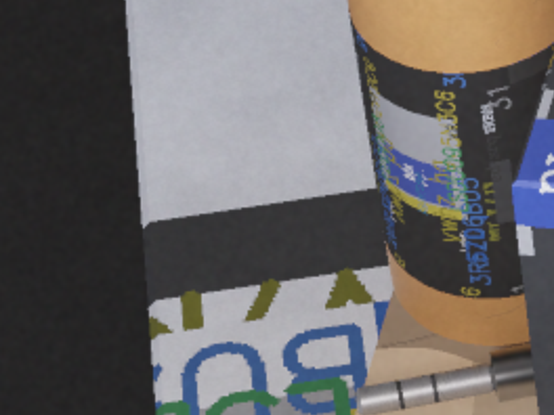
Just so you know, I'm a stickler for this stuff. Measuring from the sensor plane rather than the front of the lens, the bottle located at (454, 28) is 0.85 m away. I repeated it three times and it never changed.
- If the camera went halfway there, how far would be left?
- 0.425 m.
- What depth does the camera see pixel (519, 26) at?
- 0.853 m.
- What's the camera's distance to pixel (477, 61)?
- 0.858 m.
